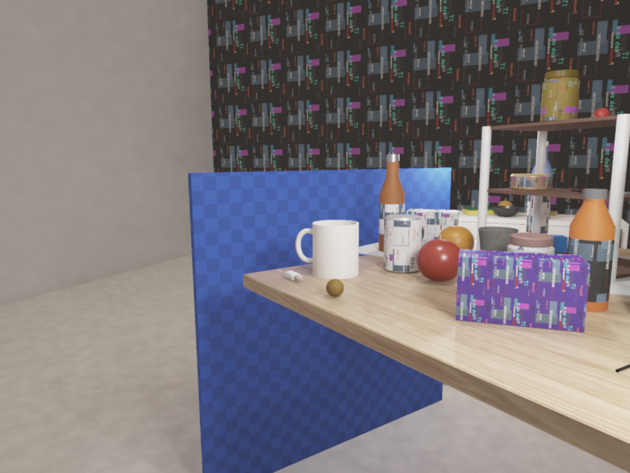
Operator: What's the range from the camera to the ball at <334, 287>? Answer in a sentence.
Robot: The camera is 0.754m from the ball at <334, 287>.
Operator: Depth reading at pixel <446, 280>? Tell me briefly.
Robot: 0.845m from the camera.
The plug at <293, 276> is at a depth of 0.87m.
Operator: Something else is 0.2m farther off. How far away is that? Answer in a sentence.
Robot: That would be 1.07m.
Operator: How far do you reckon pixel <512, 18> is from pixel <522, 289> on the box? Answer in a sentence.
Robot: It comes to 3.398m.
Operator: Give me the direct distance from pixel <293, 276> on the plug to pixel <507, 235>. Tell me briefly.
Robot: 0.413m
